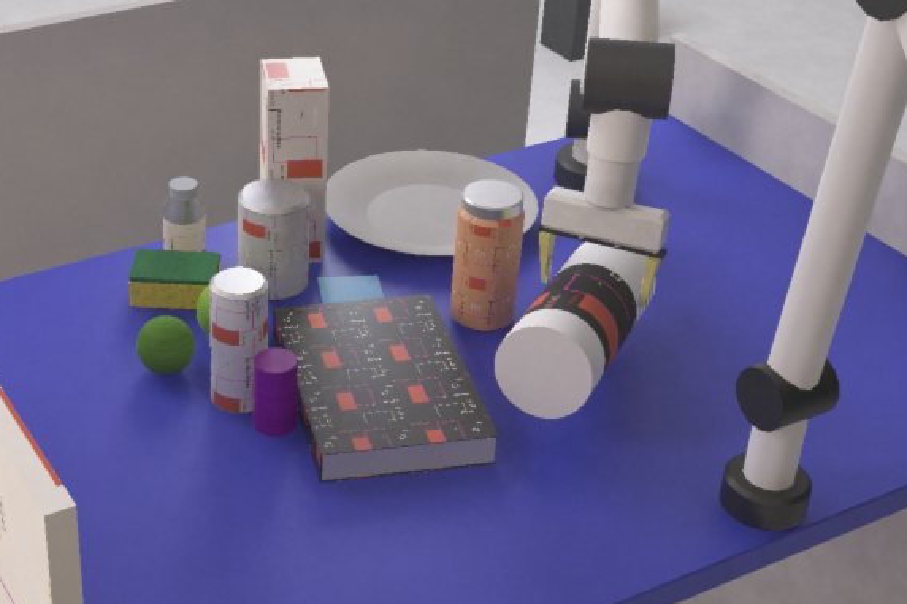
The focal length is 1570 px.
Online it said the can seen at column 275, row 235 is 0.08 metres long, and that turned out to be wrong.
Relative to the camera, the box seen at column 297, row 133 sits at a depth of 1.62 metres.
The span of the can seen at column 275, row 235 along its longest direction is 0.13 metres.
